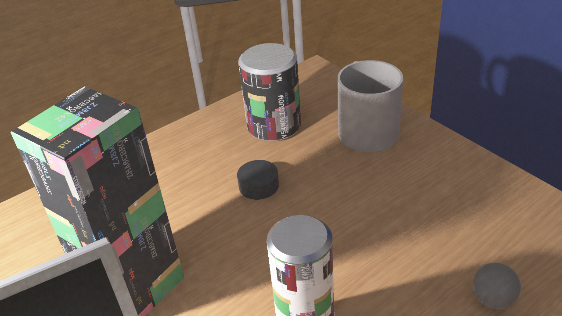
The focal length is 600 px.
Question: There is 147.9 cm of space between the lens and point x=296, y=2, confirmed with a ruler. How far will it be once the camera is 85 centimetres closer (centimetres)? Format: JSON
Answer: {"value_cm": 62.9}

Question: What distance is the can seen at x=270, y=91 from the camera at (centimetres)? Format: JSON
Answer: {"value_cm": 53.7}

